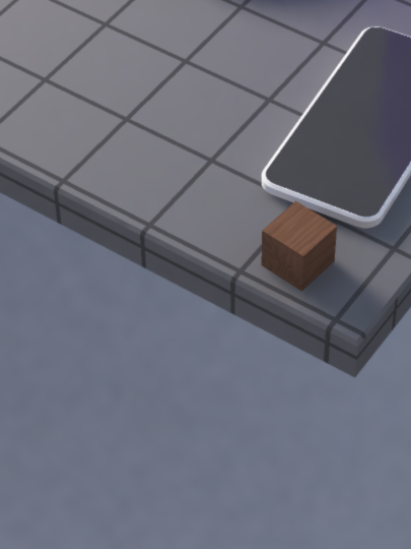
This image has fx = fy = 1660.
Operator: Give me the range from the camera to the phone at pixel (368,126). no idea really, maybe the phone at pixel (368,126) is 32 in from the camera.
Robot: about 37 in
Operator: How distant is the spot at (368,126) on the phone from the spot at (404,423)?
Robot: about 29 in
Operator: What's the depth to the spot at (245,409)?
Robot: about 64 in
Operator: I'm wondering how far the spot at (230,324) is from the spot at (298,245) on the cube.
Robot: about 34 in
